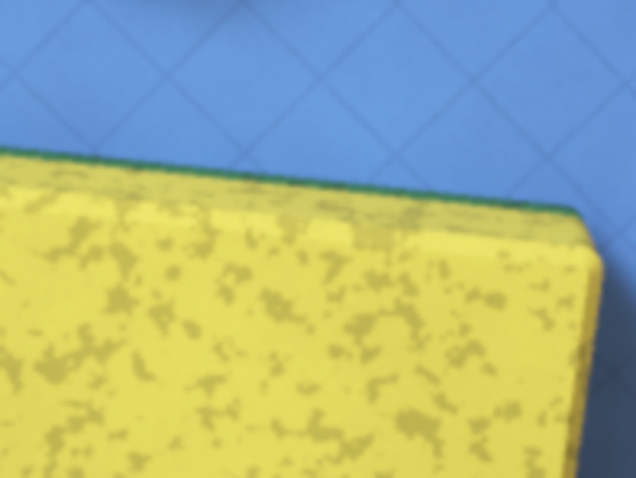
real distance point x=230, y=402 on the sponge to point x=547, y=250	4.4 cm.
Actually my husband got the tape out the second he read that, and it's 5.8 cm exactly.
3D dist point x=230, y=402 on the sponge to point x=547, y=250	5.8 cm.
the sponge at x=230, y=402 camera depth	24.7 cm.
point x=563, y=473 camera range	24.5 cm.
